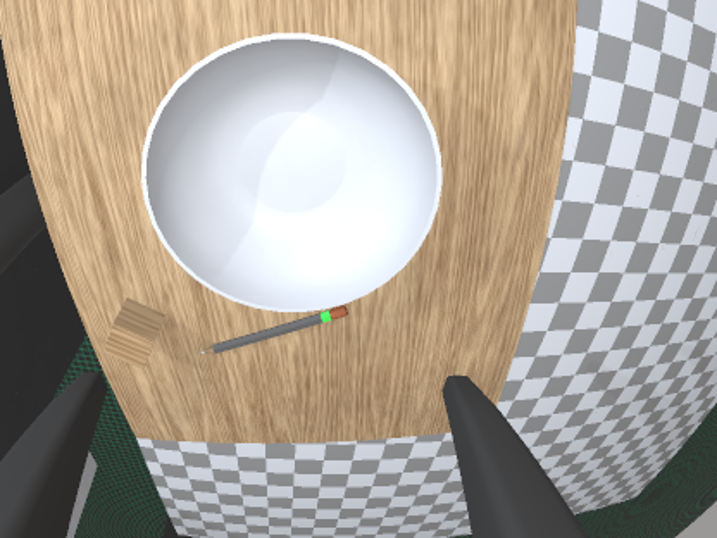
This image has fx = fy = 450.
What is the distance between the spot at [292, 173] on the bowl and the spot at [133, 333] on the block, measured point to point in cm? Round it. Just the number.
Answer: 17
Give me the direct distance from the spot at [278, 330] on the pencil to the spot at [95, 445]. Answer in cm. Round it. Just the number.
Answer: 178
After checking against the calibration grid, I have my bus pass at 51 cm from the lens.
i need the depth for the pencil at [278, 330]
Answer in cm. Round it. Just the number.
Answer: 35
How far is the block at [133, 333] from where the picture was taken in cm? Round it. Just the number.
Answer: 31
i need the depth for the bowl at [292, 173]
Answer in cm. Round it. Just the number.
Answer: 28
